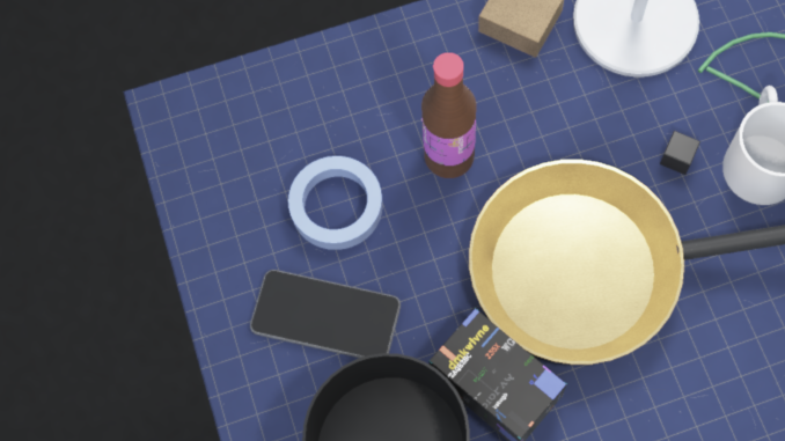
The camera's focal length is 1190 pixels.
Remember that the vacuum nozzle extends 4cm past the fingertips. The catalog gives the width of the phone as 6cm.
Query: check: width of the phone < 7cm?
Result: Yep.
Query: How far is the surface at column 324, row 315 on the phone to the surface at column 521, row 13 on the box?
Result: Straight line: 35cm.
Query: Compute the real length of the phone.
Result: 13cm end to end.
